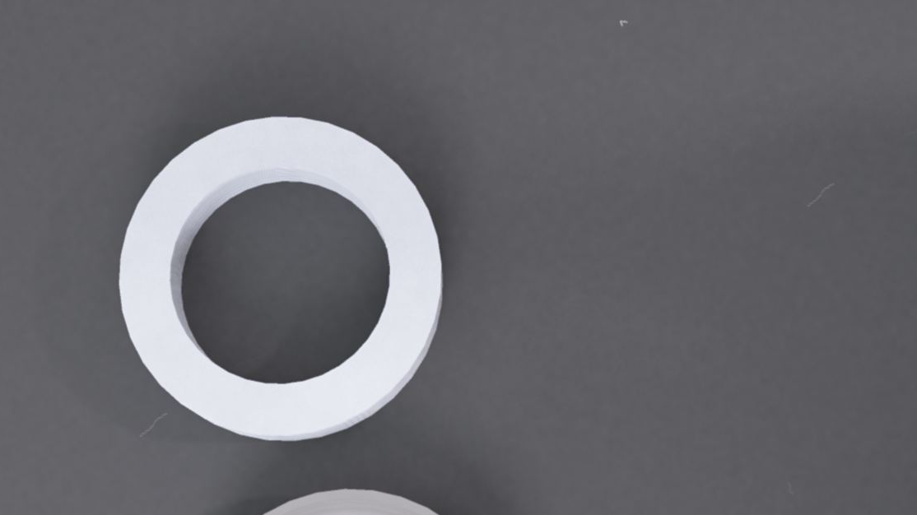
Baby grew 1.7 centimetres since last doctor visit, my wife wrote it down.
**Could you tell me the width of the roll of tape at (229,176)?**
11 centimetres

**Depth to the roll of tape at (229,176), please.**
62.5 centimetres

